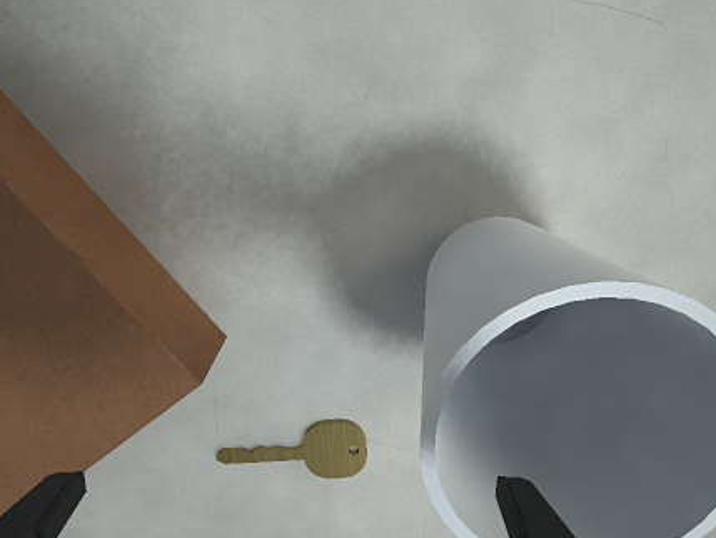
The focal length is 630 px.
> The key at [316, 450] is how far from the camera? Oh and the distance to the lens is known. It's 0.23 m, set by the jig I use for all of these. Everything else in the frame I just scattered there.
0.23 m
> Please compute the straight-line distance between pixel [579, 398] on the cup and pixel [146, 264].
0.139 m
